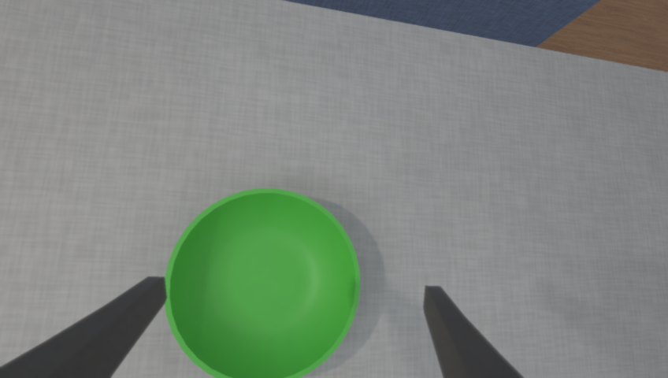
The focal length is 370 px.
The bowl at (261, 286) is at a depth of 244 mm.
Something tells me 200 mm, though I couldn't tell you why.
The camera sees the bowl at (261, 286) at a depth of 244 mm.
